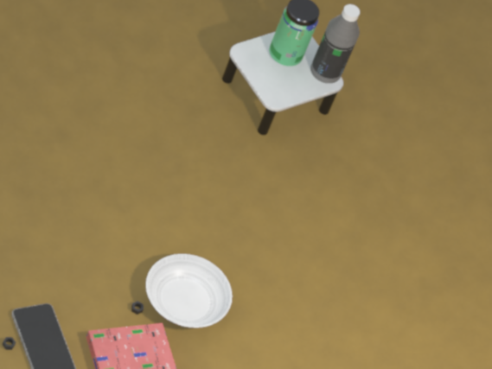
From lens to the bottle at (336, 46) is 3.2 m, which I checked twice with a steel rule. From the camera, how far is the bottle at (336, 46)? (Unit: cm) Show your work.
Distance ≈ 320.0 cm, as given
There's nothing to calculate: the depth is 320.0 cm.
